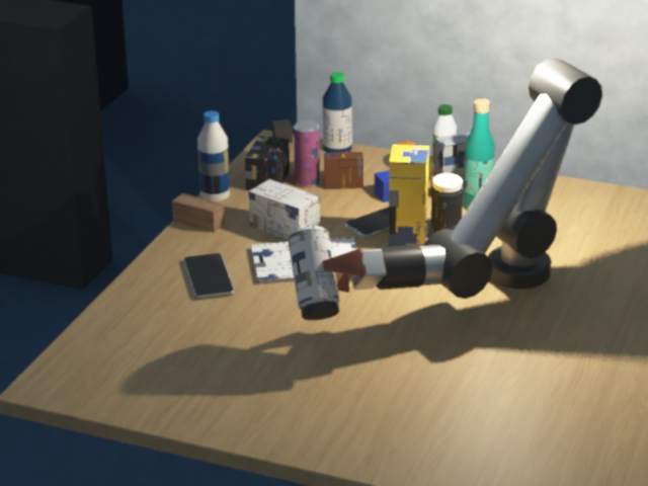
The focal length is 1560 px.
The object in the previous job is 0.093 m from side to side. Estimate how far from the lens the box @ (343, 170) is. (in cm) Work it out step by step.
Real size ≈ 8.0 cm
Edges: (324, 170), (362, 170)
Size in the image = 362 − 324 = 38 px
Distance from the camera = focal length × real size / size in the image = 1560 × 8.0 / 38 = 328.4 cm
